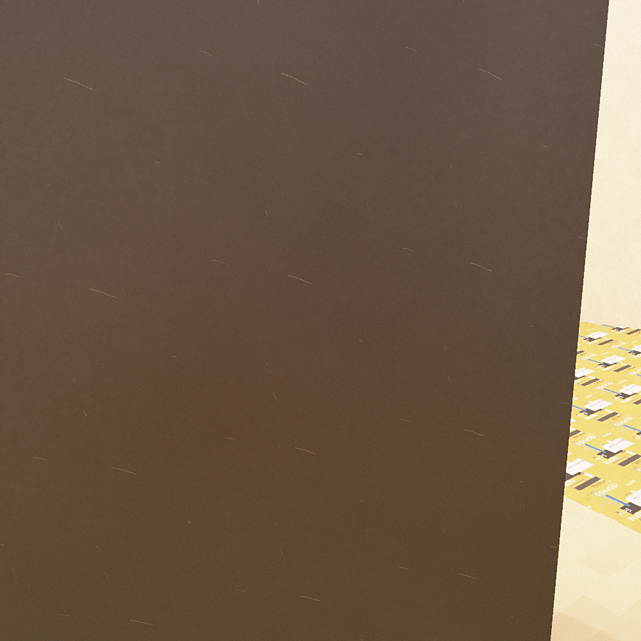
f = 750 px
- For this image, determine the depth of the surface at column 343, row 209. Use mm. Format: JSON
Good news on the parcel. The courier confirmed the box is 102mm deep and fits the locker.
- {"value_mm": 300}
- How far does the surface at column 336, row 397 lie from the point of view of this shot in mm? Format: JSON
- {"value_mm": 325}
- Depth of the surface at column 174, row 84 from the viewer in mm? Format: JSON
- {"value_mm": 274}
